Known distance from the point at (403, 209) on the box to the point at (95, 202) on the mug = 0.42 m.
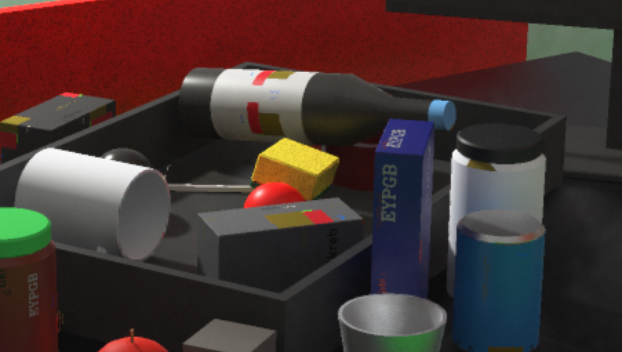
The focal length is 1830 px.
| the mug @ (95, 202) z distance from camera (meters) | 2.12 |
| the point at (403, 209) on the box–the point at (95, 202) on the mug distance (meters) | 0.42 |
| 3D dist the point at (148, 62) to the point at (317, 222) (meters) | 0.85 |
